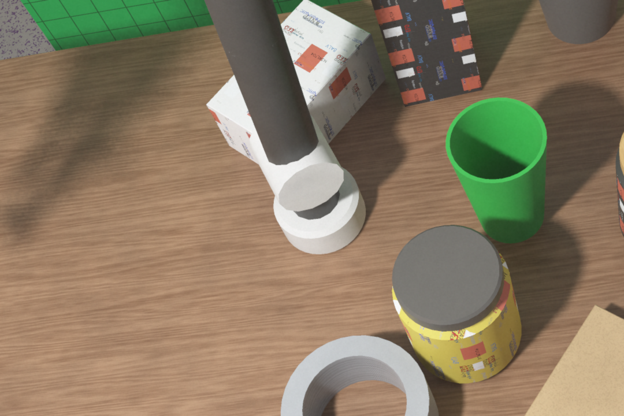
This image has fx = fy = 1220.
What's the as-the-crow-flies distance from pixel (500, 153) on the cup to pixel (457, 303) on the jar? Looks like 0.164 metres.
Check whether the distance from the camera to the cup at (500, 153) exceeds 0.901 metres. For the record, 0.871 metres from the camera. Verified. No.
